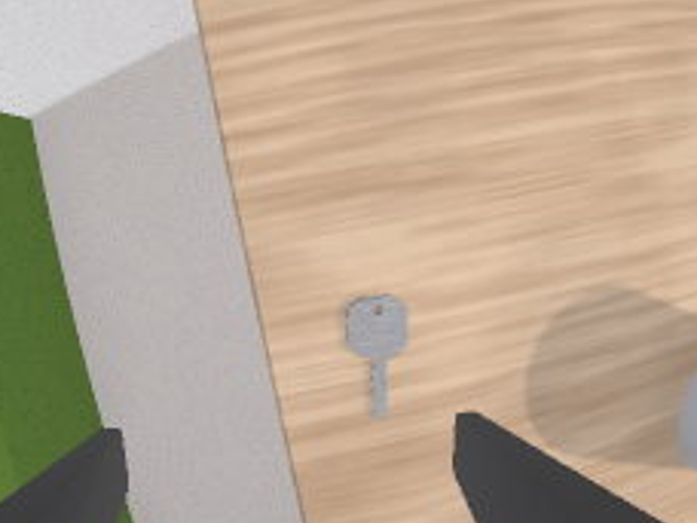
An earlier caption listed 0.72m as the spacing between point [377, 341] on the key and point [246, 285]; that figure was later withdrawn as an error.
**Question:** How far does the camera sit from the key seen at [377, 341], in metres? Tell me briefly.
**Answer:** The depth at the key seen at [377, 341] is 0.268m.

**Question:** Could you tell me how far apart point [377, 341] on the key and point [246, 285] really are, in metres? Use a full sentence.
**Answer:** Taking depth into account, point [377, 341] on the key and point [246, 285] are 0.651m apart.

